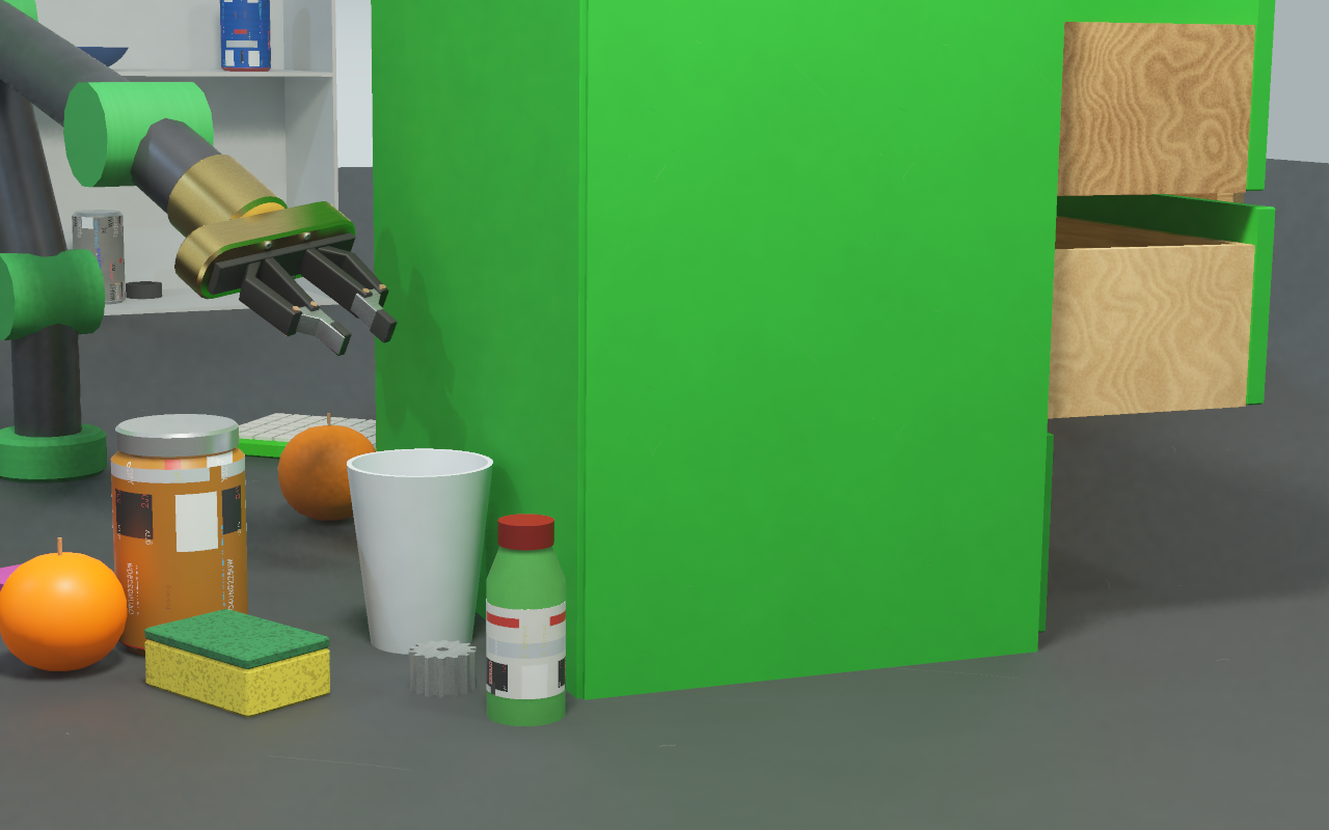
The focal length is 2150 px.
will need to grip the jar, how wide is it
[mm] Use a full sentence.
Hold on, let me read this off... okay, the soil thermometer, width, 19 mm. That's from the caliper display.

Width-wise, the jar comes in at 76 mm.

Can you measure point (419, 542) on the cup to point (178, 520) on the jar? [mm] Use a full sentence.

Measured point to point, point (419, 542) on the cup and point (178, 520) on the jar are 140 mm apart.

